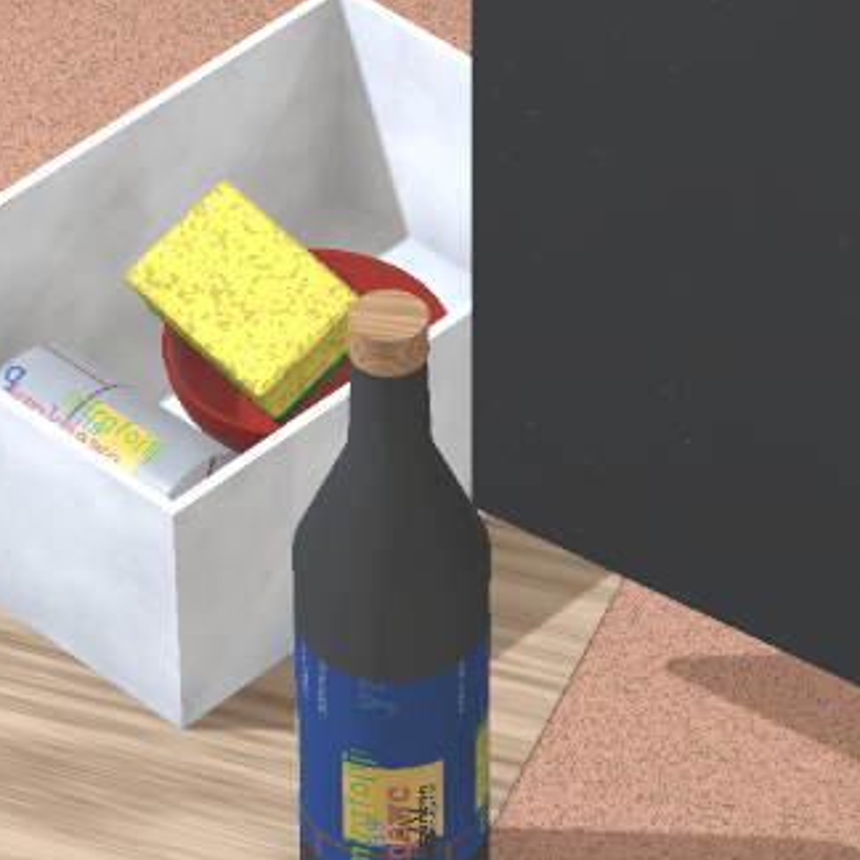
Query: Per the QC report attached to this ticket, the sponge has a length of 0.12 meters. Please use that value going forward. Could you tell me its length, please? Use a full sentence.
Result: The overall length of the sponge works out to 0.12 meters.
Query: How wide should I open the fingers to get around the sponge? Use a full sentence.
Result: The sponge measures 0.08 meters across.
